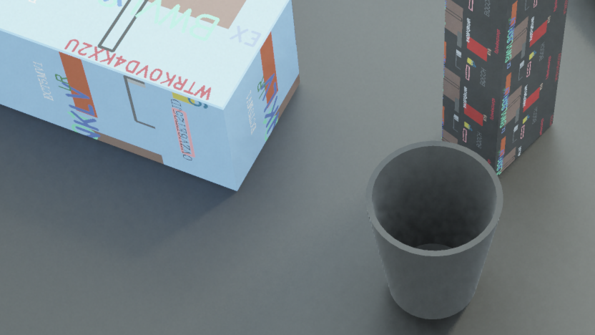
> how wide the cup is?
6.1cm
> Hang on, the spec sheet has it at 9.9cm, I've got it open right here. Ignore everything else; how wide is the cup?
9.9cm
